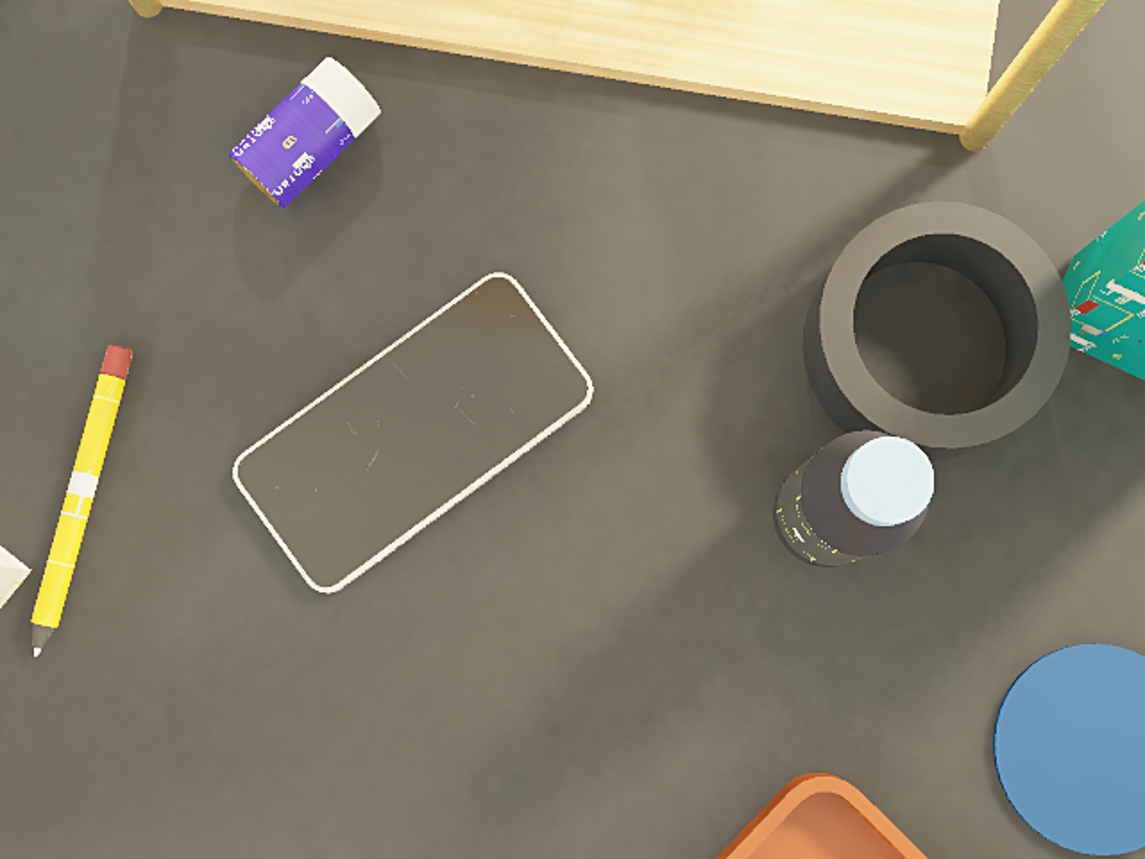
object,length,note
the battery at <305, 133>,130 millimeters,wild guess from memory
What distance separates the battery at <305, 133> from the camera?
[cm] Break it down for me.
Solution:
Actual span ≈ 6.2 cm
Edges: (254, 182), (355, 81)
Span in the image = √((355 - 254)² + (182 - 81)²) = 143 px
Focal length ≈ 1540 px
Depth = focal length × actual span / span in the image = 1540 × 6.2 / 143 = 66.8 cm
